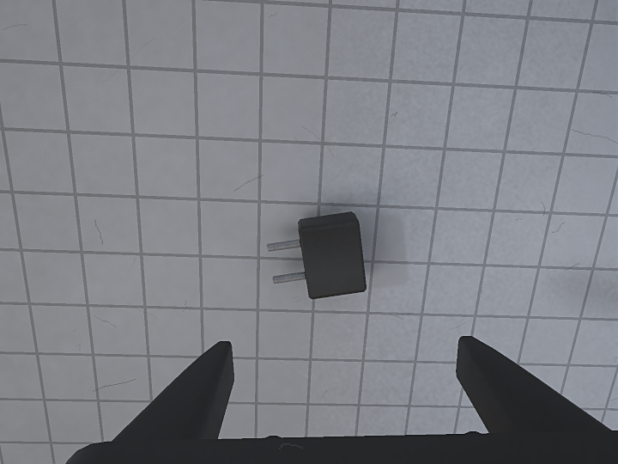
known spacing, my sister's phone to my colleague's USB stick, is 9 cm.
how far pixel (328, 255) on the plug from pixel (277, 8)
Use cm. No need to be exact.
12
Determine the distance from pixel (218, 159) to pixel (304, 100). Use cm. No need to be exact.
5
